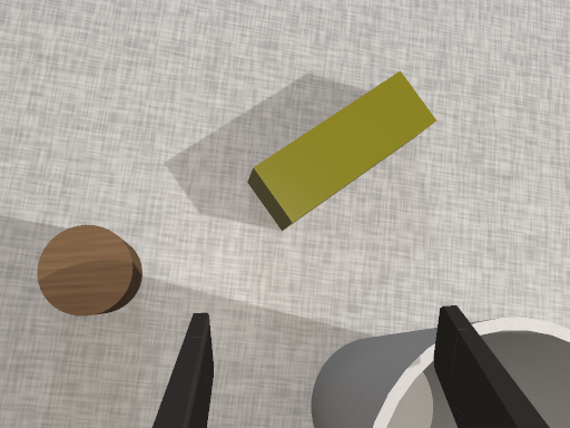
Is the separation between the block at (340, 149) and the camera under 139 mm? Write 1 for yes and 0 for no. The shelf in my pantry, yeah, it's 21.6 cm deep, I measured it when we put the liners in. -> 0
